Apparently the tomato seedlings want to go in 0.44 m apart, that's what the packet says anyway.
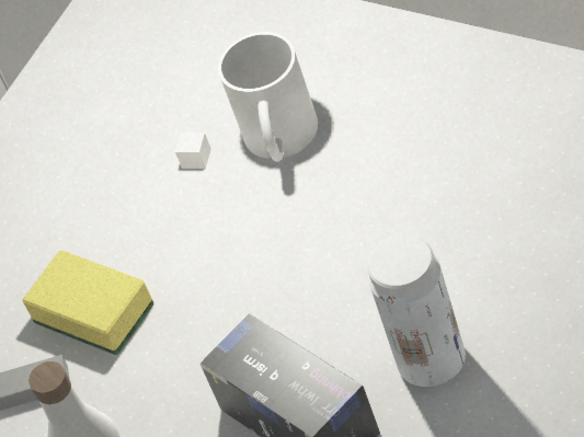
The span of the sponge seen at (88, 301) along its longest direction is 0.11 m.
